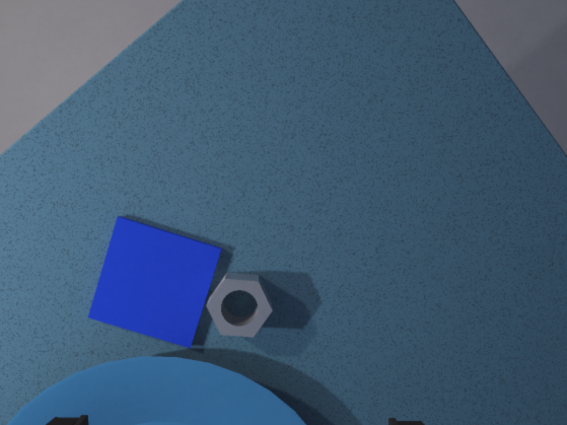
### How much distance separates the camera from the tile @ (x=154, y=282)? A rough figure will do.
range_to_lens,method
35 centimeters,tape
35 centimeters.

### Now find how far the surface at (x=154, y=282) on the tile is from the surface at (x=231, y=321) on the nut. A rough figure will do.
Around 7 centimeters.

